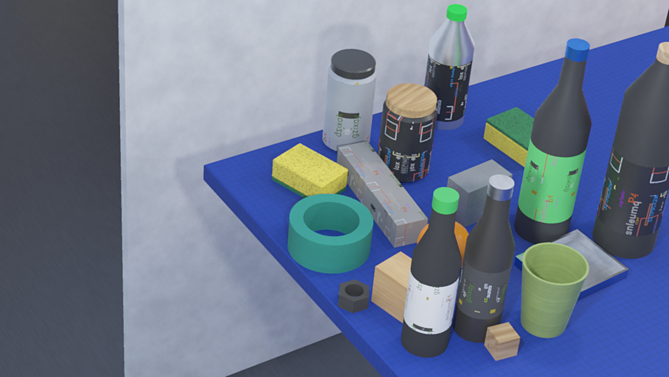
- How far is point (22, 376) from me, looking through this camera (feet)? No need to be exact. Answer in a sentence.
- I'd estimate 9 ft.
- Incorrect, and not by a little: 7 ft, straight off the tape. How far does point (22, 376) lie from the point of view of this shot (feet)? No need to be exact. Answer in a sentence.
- No need to estimate: it's 7 ft.
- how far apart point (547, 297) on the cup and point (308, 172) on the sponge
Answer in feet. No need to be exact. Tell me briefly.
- Straight line: 1 ft.
